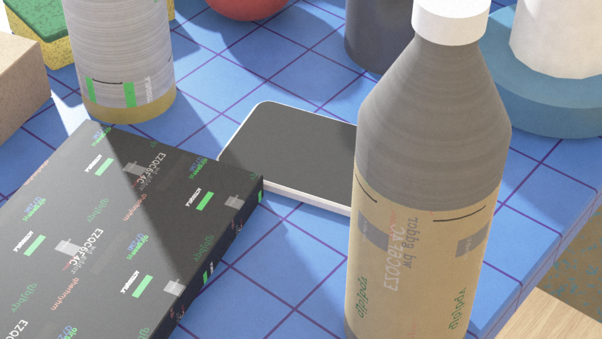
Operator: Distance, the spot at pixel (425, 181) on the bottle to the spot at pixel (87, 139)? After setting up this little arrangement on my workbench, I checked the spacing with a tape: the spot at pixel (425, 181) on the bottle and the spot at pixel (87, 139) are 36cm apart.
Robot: It comes to 36cm.
